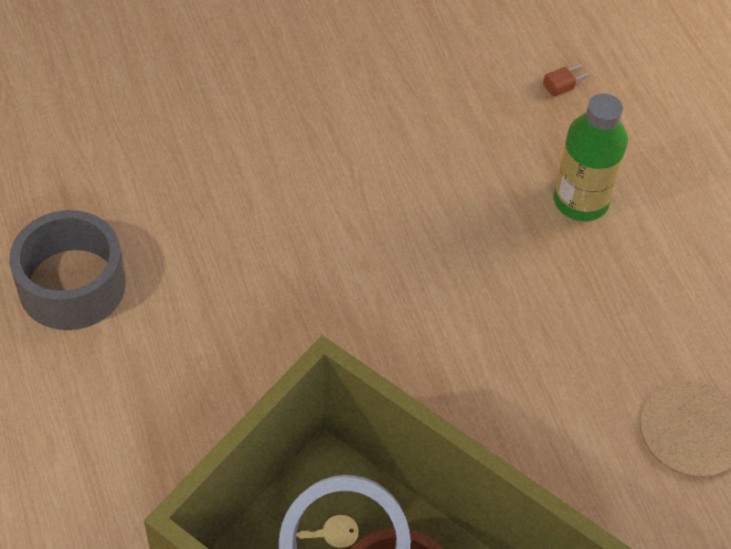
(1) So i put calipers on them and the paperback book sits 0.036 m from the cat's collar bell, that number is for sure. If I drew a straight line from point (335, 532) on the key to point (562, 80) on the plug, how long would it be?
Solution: Around 0.523 m
